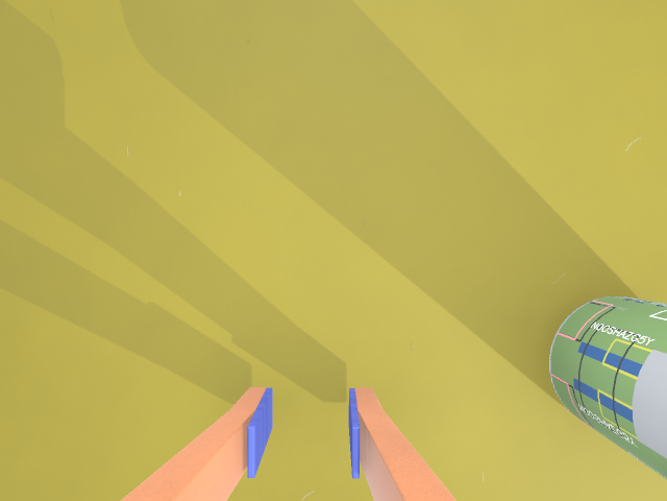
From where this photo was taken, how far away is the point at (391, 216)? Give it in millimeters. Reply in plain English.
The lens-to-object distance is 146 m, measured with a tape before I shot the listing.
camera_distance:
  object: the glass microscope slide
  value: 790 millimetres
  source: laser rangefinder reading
About 146 millimetres, going by the photo. Is 146 m a typo?
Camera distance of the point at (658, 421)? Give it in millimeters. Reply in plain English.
Close to 96 millimetres.
